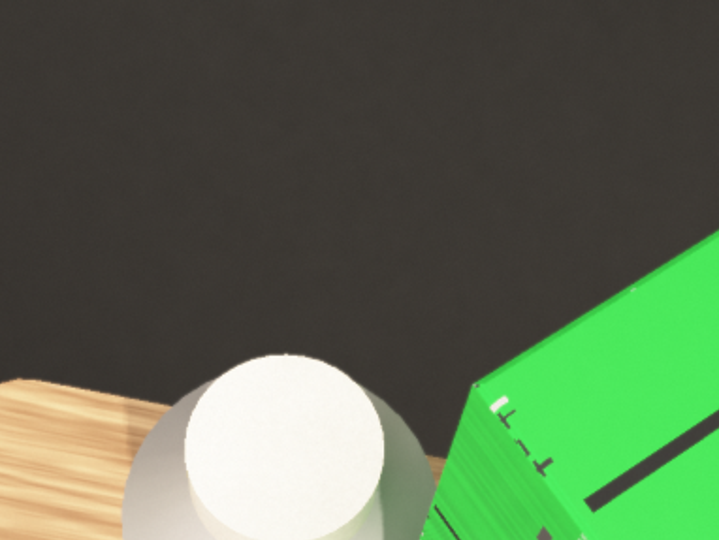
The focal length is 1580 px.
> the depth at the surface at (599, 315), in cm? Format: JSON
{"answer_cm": 16.1}
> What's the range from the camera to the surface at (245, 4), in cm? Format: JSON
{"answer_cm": 120.7}
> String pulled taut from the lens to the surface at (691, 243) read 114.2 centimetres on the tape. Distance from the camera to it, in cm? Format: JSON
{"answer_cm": 114.2}
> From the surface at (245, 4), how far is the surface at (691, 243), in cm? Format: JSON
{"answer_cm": 37.9}
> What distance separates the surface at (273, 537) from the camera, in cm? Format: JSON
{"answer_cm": 23.2}
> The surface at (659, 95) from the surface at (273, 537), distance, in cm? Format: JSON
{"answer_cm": 100.7}
